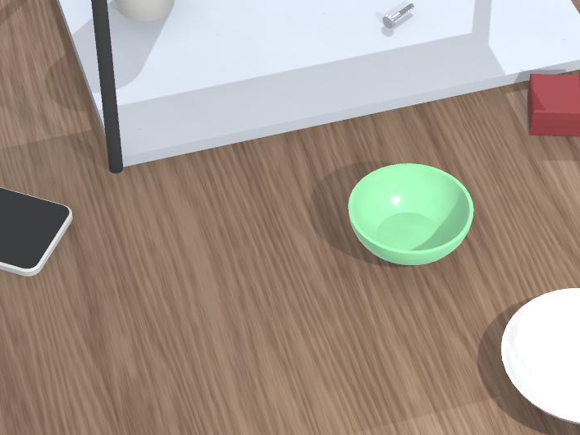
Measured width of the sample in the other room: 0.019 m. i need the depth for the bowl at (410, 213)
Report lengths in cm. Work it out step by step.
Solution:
True size ≈ 9.7 cm
Edge pixels: (349, 214), (472, 214)
Size in pixels = 472 - 349 = 123 px
Focal length ≈ 1810 px
Depth = focal length × true size / size in pixels = 1810 × 9.7 / 123 = 142.7 cm
